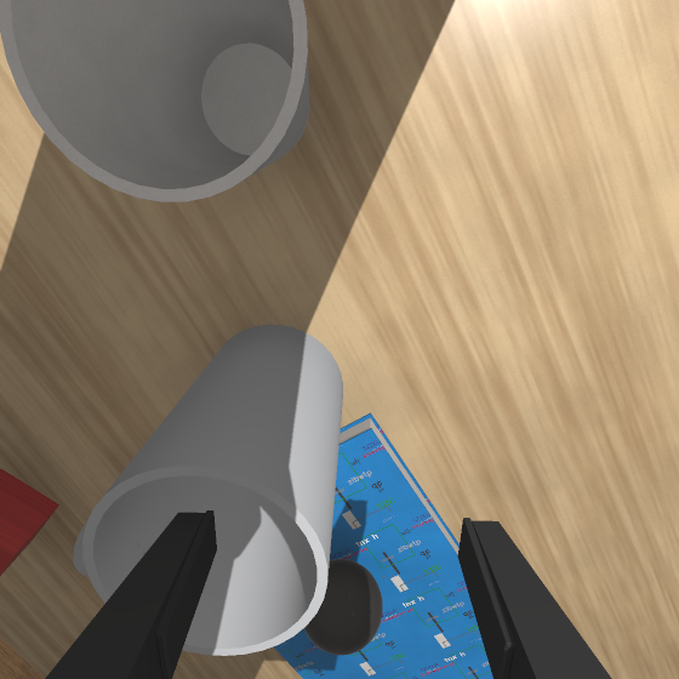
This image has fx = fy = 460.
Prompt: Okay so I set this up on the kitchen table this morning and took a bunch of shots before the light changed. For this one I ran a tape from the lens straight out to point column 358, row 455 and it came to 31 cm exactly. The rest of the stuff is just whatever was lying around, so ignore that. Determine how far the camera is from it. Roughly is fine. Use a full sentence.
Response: Seen from the camera, point column 358, row 455 lies at a depth of 31 cm.

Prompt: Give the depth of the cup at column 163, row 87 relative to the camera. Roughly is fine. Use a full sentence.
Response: The camera is separated from the cup at column 163, row 87 by 21 cm.

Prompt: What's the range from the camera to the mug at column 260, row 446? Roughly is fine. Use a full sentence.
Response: The camera sees the mug at column 260, row 446 at a depth of 18 cm.

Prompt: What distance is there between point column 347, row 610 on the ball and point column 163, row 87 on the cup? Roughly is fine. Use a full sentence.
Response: Measured point to point, point column 347, row 610 on the ball and point column 163, row 87 on the cup are 32 cm apart.

